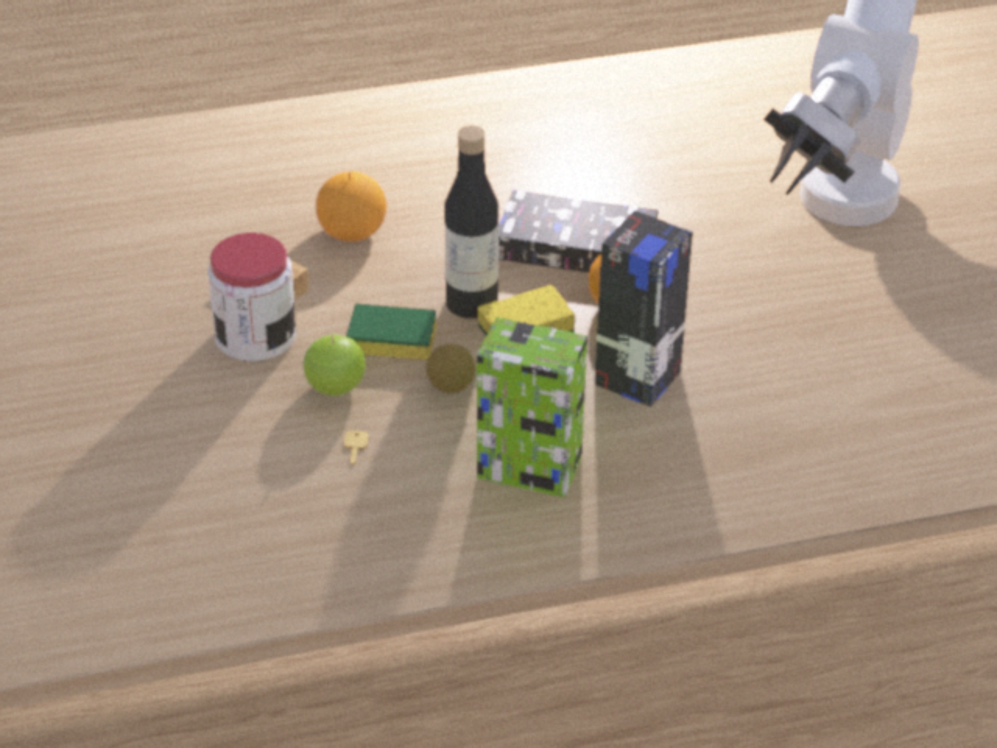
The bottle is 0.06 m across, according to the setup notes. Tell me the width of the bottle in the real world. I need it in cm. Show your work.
Actual size = 6.0 cm (from the question)
There's nothing to calculate: the width is 6.0 cm.
